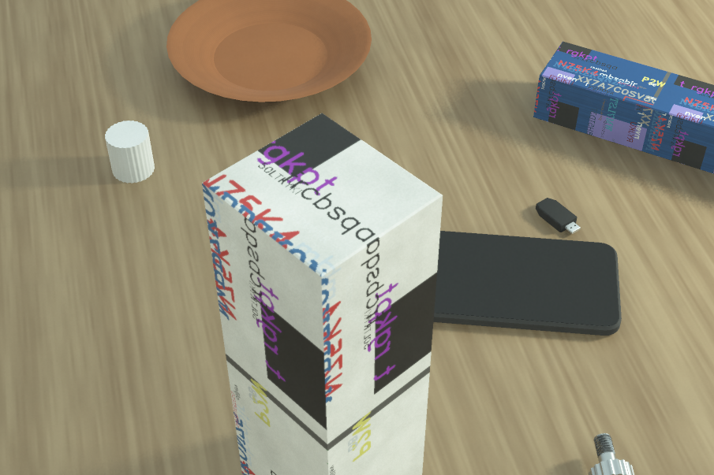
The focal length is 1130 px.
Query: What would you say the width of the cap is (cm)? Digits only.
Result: 2.9
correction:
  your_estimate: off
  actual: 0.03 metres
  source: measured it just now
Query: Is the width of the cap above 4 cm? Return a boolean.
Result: false
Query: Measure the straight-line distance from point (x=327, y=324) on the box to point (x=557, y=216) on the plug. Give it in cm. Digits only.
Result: 35.7
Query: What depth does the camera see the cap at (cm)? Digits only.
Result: 80.2
